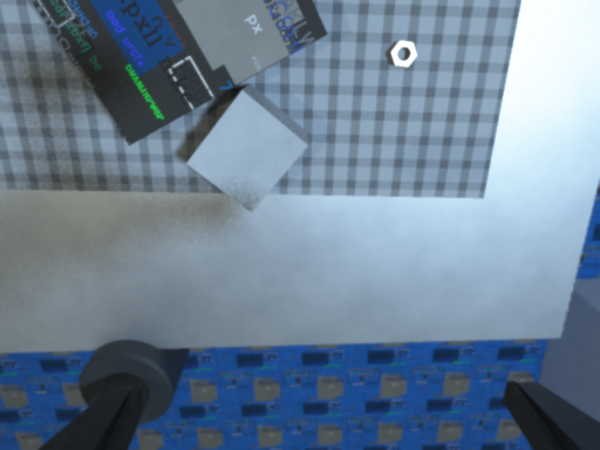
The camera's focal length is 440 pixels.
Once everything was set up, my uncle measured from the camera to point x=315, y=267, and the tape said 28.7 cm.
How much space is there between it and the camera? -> 28.7 cm.
